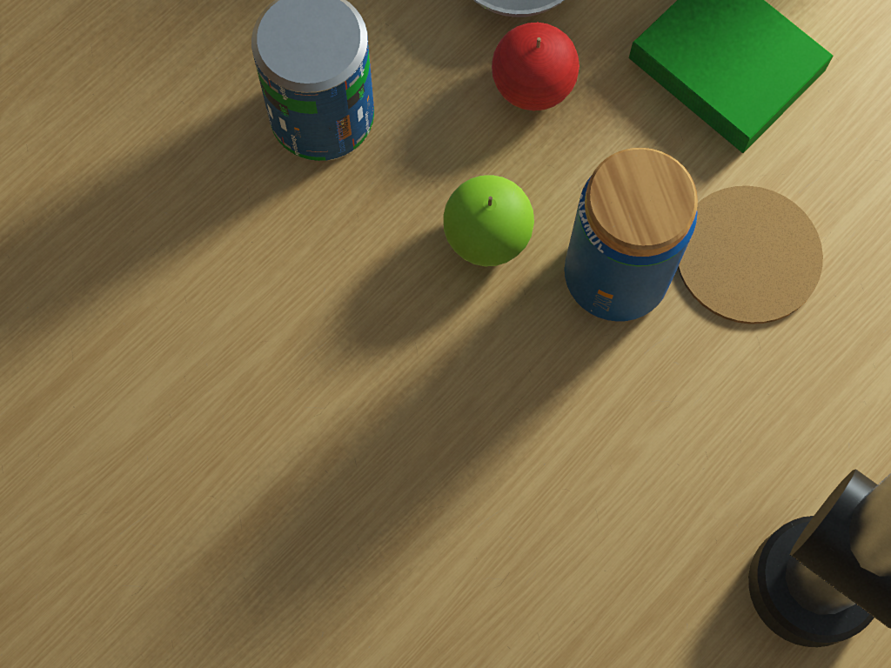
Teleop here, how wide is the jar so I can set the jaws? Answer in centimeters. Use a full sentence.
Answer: Edge to edge, the jar spans 6.9cm.
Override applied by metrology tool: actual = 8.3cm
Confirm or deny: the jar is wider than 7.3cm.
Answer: Yes.
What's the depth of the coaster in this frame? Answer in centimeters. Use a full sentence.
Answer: The camera is separated from the coaster by 116.9cm.
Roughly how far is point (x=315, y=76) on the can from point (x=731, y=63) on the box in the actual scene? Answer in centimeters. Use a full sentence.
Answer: The segment joining point (x=315, y=76) on the can and point (x=731, y=63) on the box has a length of 35.9cm.
